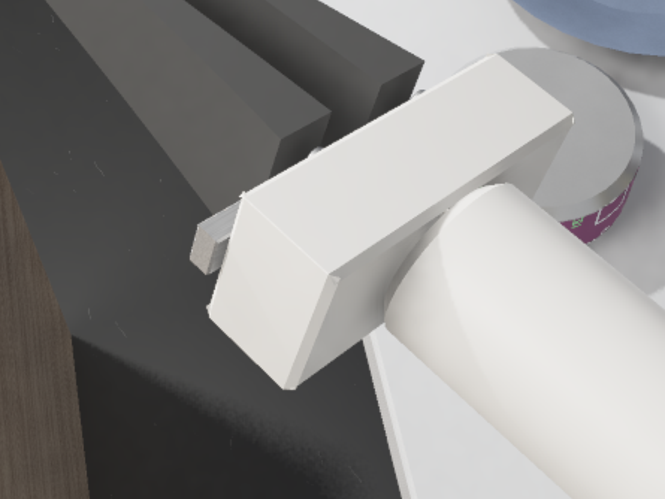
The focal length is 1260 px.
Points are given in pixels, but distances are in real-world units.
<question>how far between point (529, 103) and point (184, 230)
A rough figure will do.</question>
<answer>1.07 m</answer>
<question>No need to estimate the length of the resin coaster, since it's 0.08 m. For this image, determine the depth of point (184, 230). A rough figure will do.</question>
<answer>1.33 m</answer>
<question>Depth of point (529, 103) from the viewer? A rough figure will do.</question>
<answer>0.28 m</answer>
